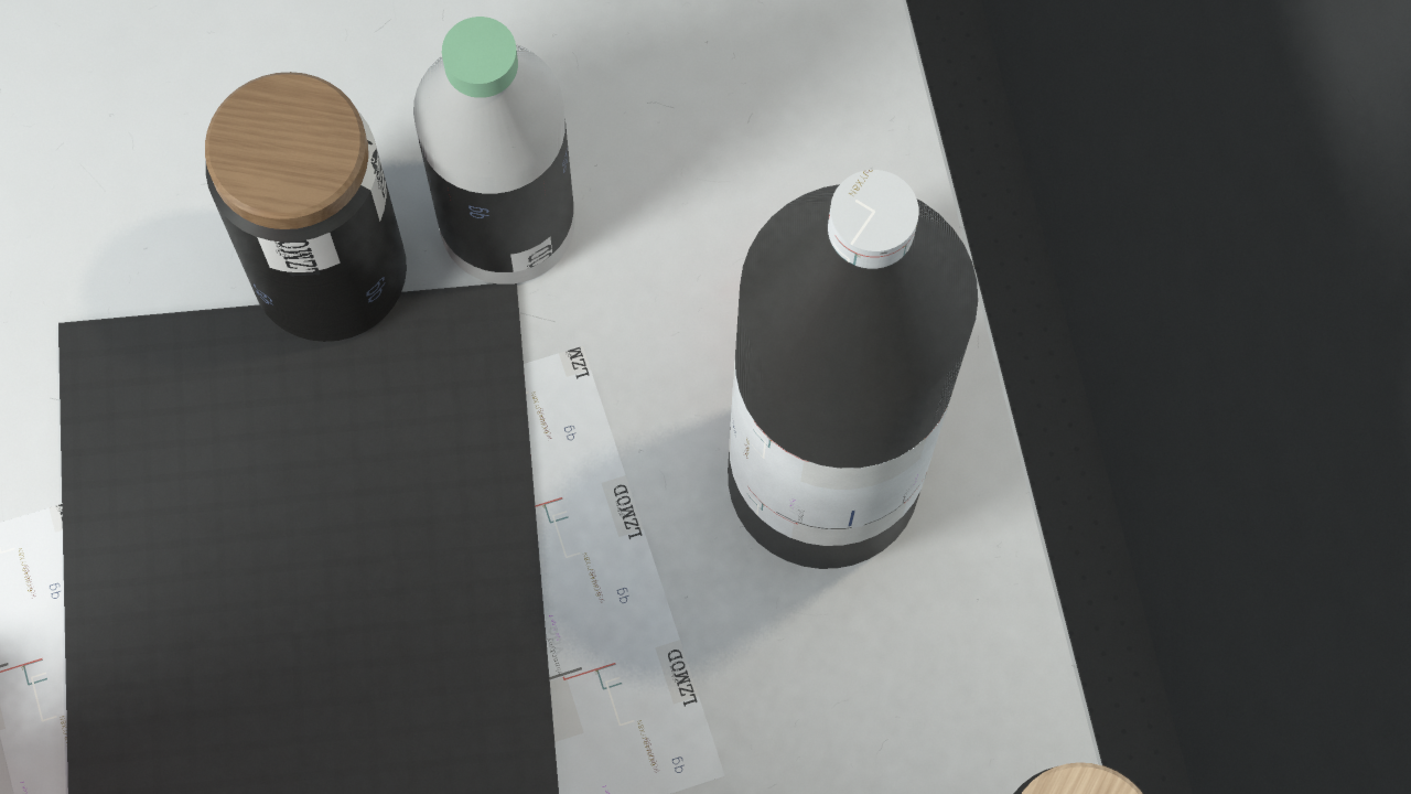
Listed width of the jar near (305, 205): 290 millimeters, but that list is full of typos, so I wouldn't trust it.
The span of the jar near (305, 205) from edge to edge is 69 millimeters.
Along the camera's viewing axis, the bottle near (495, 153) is 1054 millimeters out.
